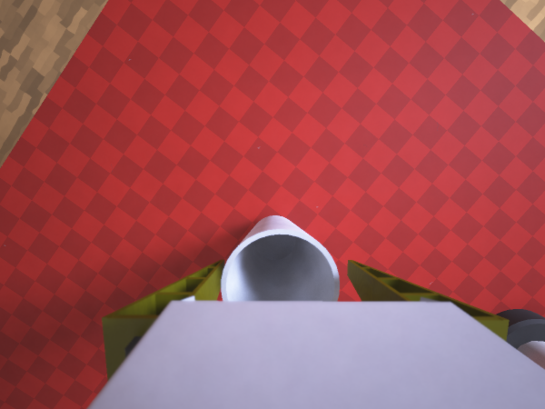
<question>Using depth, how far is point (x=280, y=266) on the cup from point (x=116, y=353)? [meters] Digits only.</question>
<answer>0.157</answer>
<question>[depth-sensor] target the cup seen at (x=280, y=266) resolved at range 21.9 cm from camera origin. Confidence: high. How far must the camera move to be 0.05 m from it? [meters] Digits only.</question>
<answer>0.169</answer>
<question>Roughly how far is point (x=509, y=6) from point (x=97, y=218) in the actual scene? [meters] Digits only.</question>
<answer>1.47</answer>
